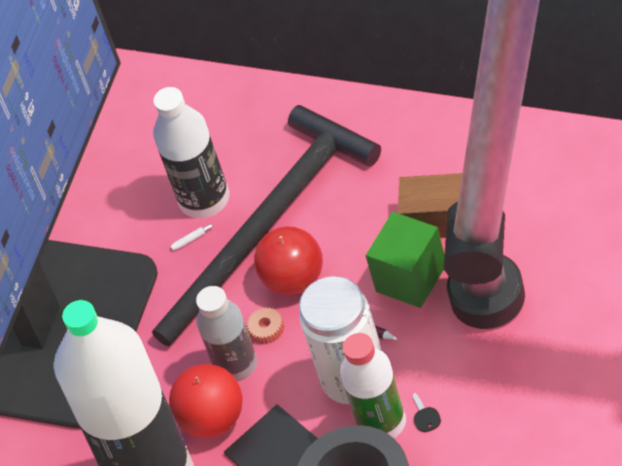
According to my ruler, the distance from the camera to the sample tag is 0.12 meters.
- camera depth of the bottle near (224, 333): 2.85 meters
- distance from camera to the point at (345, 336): 2.78 meters
